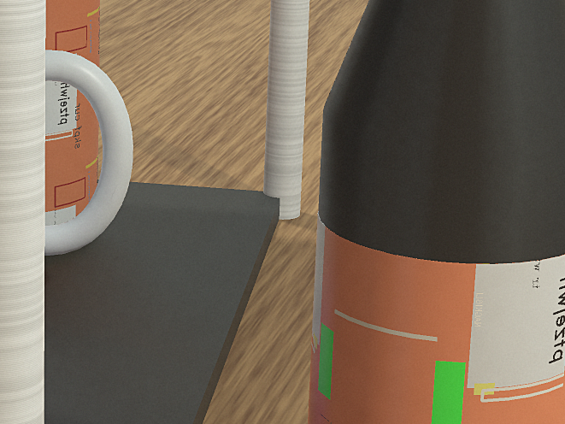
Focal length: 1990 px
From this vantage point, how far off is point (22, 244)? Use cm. 31.8 centimetres
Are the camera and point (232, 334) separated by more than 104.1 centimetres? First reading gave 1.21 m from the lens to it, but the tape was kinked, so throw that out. no
